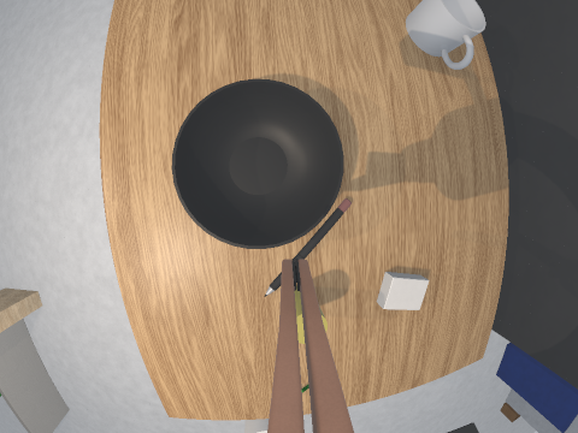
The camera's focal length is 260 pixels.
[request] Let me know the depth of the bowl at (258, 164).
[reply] About 273 mm
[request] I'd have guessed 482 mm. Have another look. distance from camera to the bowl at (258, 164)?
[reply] About 273 mm
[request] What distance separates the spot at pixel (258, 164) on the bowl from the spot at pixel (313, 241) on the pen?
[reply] About 104 mm
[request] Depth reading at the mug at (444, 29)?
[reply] About 217 mm
